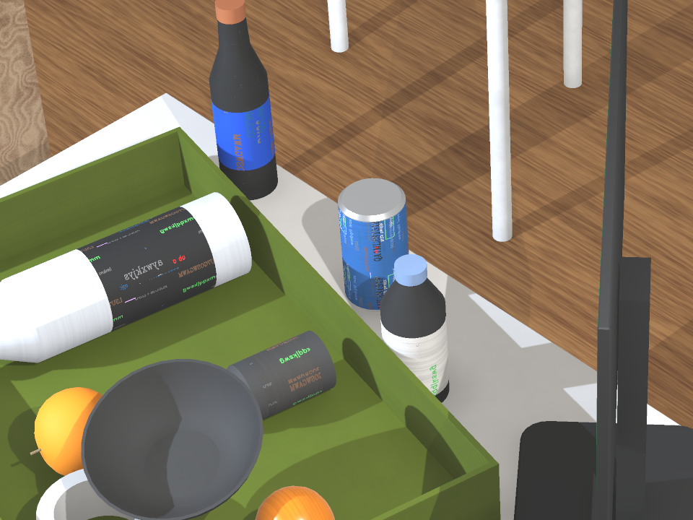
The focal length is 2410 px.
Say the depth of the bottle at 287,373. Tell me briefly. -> About 7 ft.
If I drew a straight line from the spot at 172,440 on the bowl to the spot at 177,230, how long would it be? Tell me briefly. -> Around 1 ft.
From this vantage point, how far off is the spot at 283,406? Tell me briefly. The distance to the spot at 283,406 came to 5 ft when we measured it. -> 5 ft from the camera.
